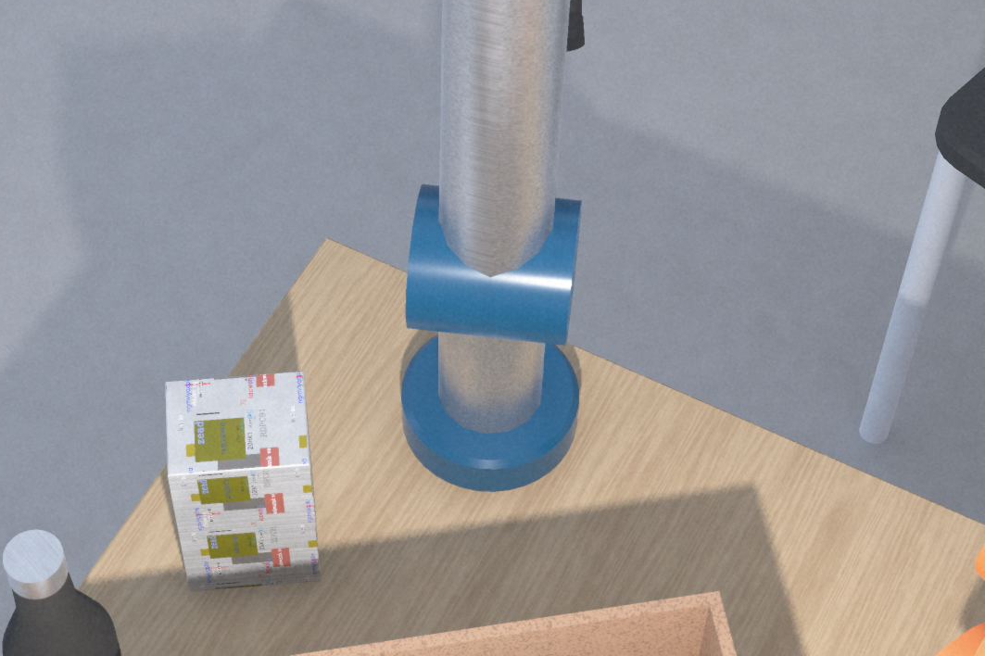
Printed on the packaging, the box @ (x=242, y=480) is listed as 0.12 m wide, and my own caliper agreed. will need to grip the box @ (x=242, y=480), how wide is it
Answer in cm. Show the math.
Actual size = 12.0 cm (given)
There's nothing to calculate: the width is 12.0 cm.
